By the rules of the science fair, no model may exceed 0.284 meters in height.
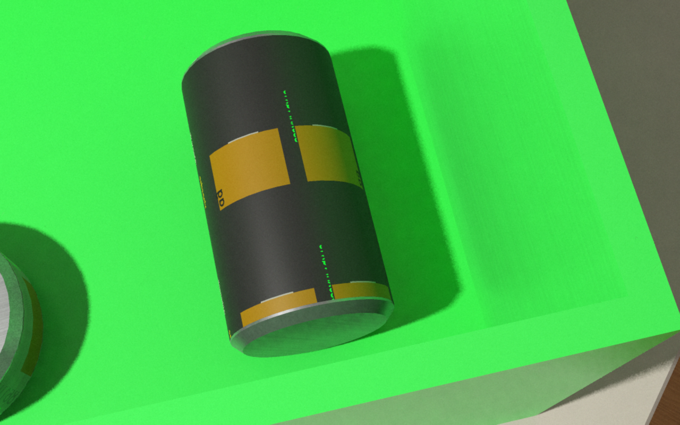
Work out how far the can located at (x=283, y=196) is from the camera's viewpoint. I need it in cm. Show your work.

True size ≈ 6.4 cm
Opposite edges: (204, 207), (360, 175)
Size in pixels = √((360 - 204)² + (207 - 175)²) = 159 px
Focal length ≈ 910 px
Depth = focal length · true size / size in pixels = 910 · 6.4 / 159 = 36.6 cm
